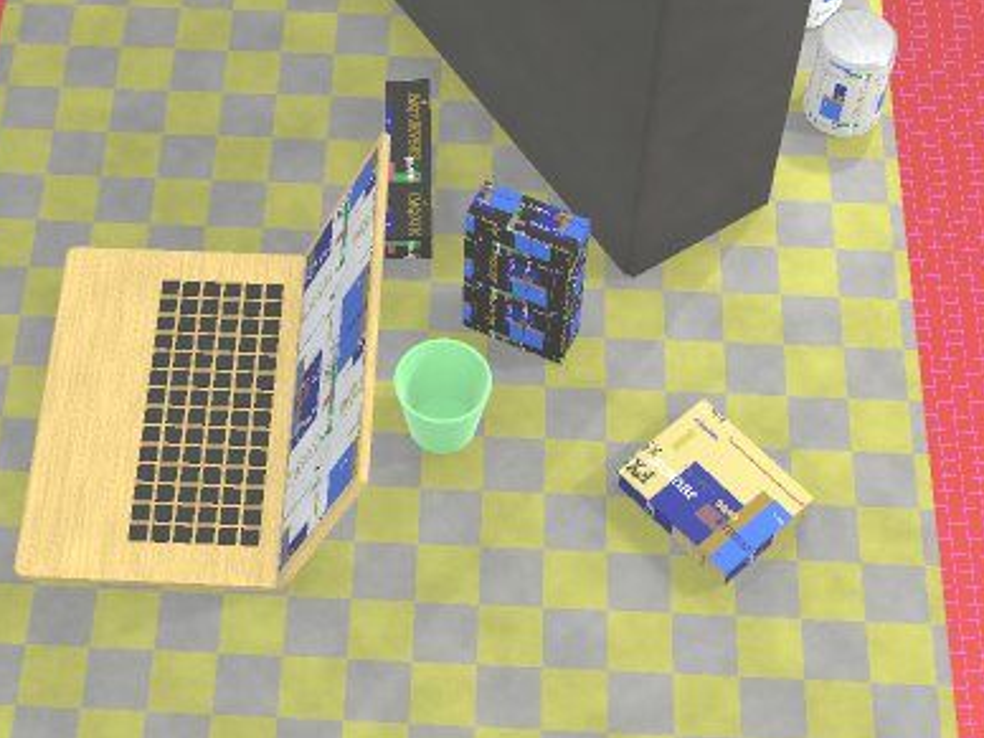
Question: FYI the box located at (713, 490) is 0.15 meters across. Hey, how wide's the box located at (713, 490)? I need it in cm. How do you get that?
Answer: Real size = 15.0 cm (your figure)
Answer: 15.0 cm
